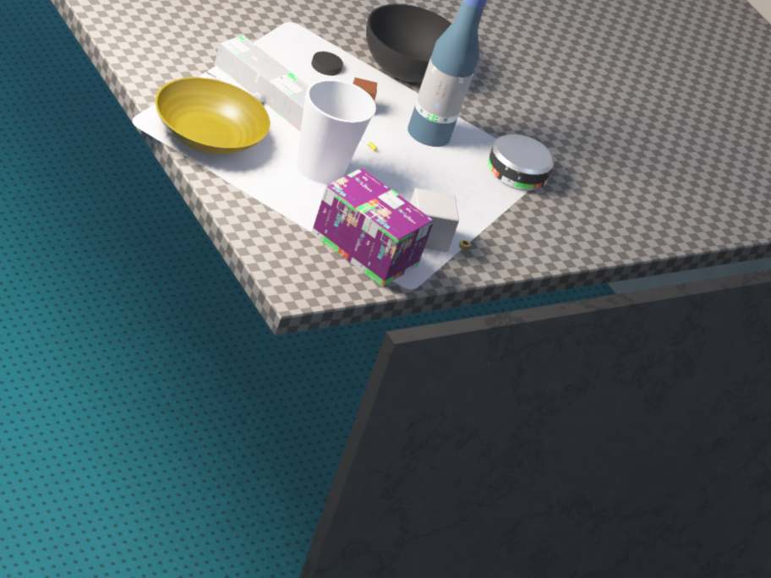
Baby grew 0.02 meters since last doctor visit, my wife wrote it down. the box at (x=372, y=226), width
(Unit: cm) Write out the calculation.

Depth: about 271.0 cm
Edge pixels: (347, 259), (396, 192)
Apparent size = sqrt((396 - 347)^2 + (259 - 192)^2) = 83 px
Focal length: about 2220 px
True size = depth * apparent size / focal length = 271.0 * 83 / 2220 = 10.1 cm
